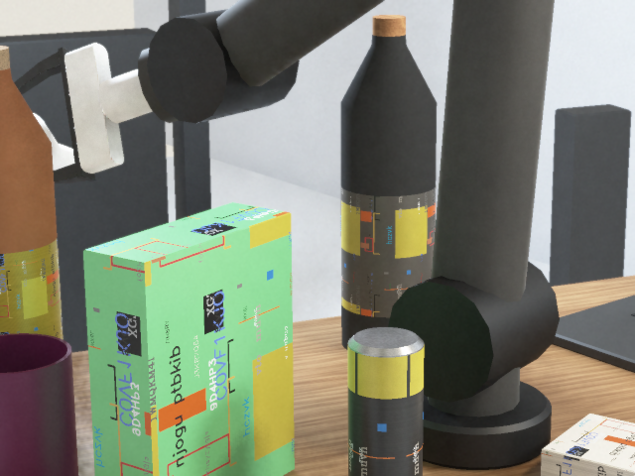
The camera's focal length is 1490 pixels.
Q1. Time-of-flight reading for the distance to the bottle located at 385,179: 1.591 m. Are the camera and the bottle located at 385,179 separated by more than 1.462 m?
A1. Yes

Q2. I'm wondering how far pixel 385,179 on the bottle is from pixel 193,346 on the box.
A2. 0.44 m

